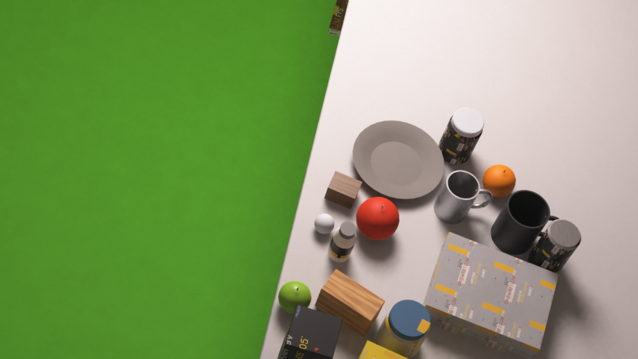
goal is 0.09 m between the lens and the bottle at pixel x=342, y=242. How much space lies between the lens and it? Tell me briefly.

Looks like 2.13 m.

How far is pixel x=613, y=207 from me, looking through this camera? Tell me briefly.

About 2.37 m from the camera.

